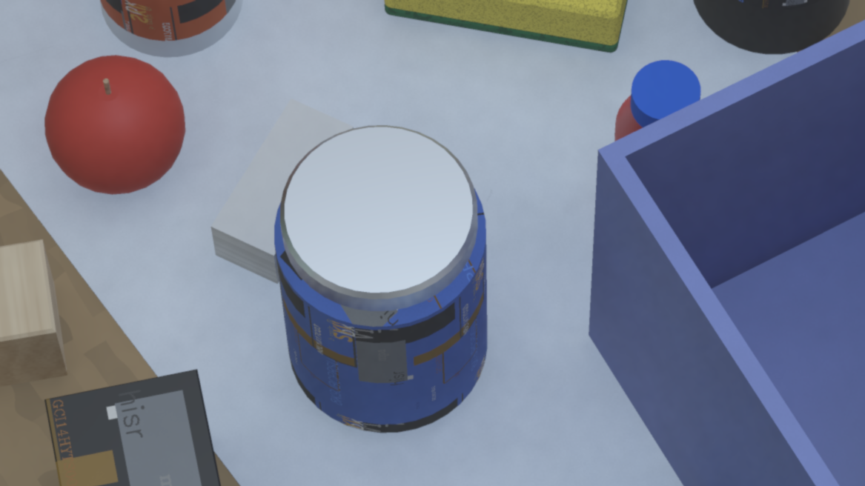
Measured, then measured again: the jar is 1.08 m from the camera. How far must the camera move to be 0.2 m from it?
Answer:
0.88 m.
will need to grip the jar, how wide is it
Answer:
About 0.07 m.
